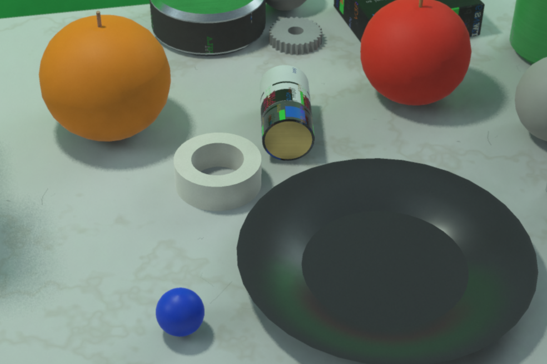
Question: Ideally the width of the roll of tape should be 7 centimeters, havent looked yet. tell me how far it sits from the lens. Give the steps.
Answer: True span ≈ 5.2 cm
Endpoints: (174, 172), (260, 172)
Span in the image = 260 - 174 = 86 px
Focal length ≈ 1040 px
Depth = focal length × true span / span in the image = 1040 × 5.2 / 86 = 62.9 cm
